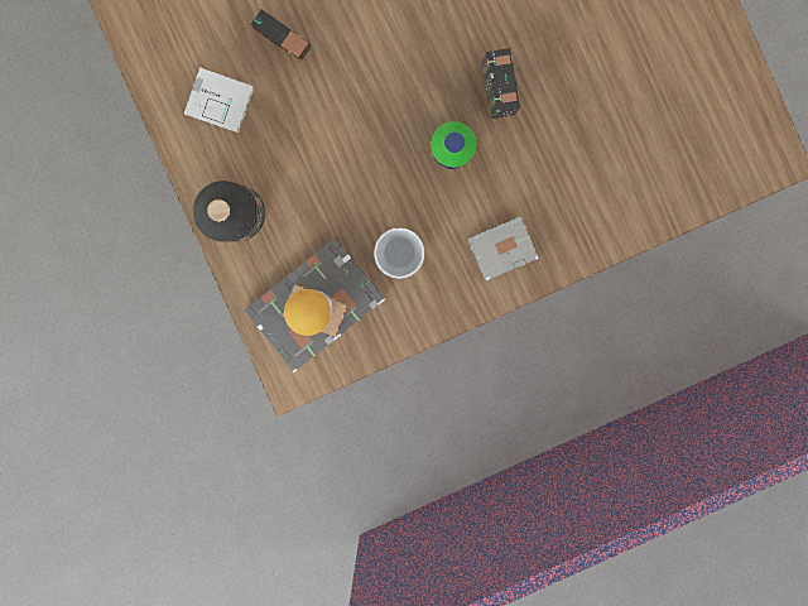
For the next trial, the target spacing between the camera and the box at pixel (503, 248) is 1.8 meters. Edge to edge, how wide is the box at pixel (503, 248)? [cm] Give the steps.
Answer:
Distance from the camera ≈ 304.6 cm
Edges: (476, 259), (529, 237)
Apparent span = √((529 - 476)² + (259 - 237)²) = 57 px
Focal length ≈ 1980 px
Real span = distance from the camera × apparent span / focal length = 304.6 × 57 / 1980 = 8.8 cm
